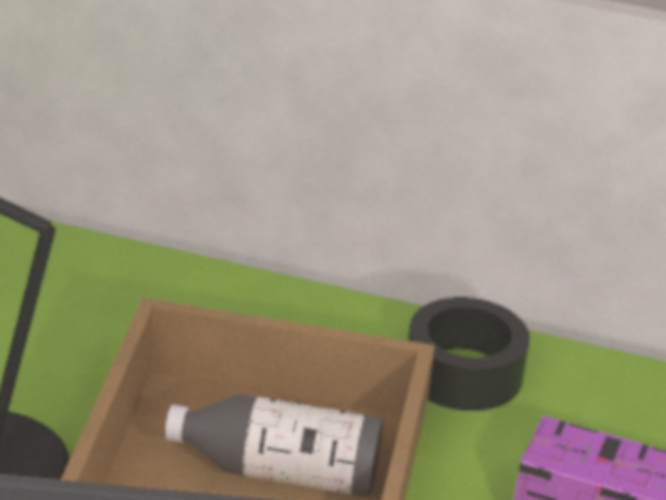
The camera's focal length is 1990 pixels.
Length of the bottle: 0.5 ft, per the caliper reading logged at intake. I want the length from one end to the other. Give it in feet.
0.5 ft

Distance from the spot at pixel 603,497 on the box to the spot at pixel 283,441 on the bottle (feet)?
0.7 ft

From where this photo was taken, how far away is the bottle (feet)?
4.5 ft

